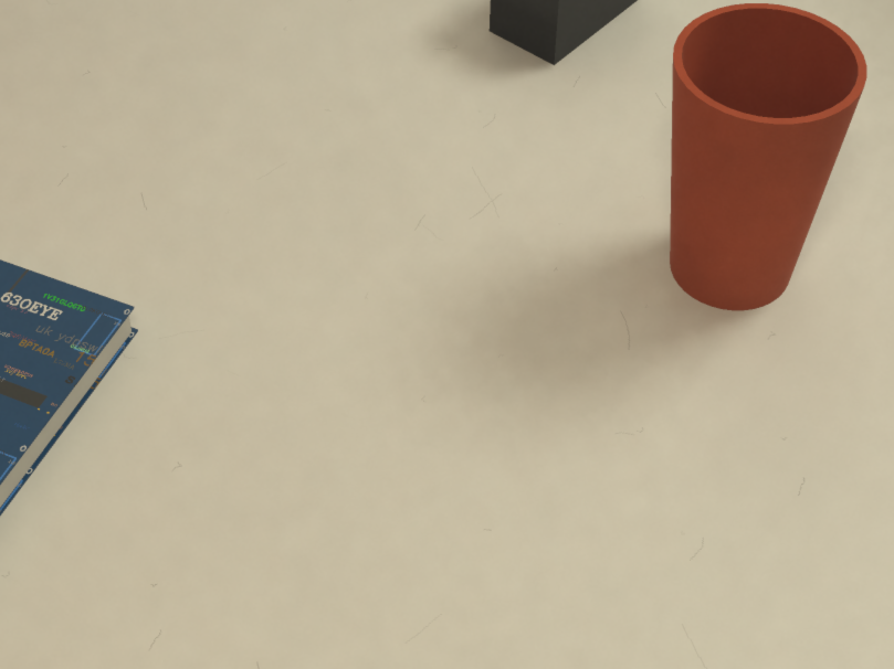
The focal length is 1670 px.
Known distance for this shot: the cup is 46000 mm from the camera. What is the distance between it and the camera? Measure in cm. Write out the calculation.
46000 mm can't be right, so I'll go by the picture.
True size ~ 5.7 cm
Opposite edges: (671, 125), (825, 184)
Size in pixels = sqrt((825 - 671)**2 + (184 - 125)**2) = 165 px
Distance from the camera = focal length * true size / size in pixels = 1670 * 5.7 / 165 = 57.7 cm
